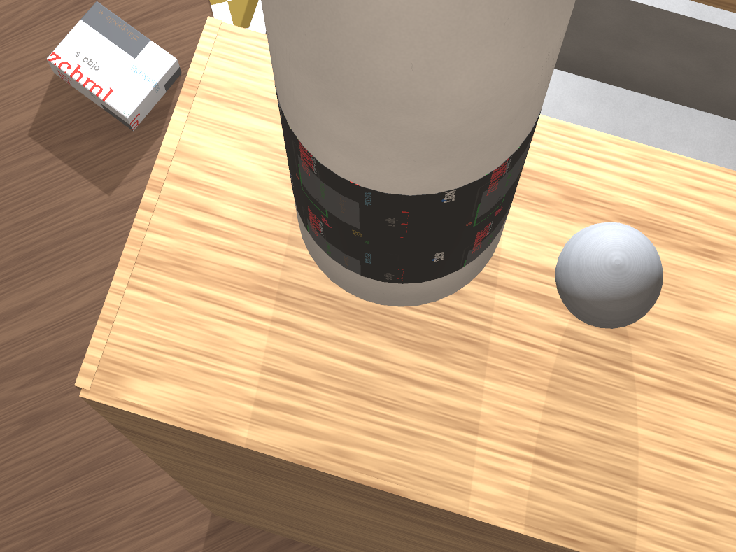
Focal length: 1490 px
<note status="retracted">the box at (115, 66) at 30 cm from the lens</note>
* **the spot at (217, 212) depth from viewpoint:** 63 cm.
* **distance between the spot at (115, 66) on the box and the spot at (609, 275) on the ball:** 71 cm.
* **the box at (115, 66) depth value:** 119 cm.
